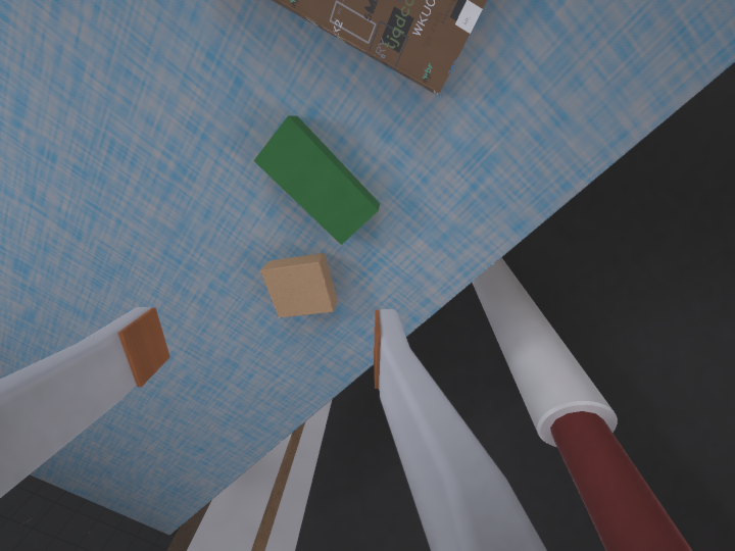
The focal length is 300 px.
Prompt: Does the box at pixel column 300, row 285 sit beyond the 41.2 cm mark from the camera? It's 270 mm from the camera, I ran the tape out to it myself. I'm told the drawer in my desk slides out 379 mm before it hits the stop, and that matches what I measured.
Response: no

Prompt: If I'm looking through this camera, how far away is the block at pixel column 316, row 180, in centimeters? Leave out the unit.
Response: 22.5

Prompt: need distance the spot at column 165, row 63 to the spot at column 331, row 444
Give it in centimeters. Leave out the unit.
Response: 97.9

